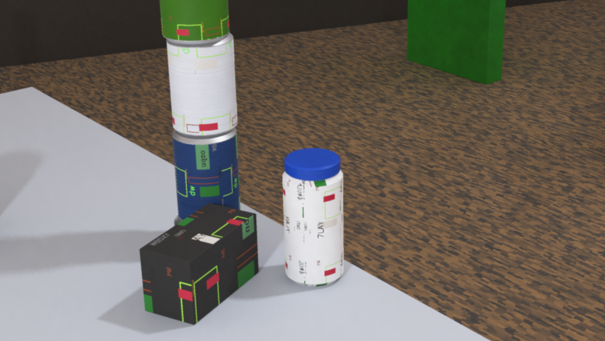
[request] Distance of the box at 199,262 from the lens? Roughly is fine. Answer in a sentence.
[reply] It's roughly 106 centimetres from the lens.
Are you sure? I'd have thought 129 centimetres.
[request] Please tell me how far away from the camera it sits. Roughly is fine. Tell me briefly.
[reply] Looks like 106 centimetres.
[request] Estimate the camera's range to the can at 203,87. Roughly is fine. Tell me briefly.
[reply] Estimated at 114 centimetres.
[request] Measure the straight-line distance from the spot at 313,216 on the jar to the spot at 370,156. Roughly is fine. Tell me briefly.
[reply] Looks like 239 centimetres.
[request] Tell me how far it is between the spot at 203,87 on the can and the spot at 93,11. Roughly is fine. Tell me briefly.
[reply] Close to 357 centimetres.
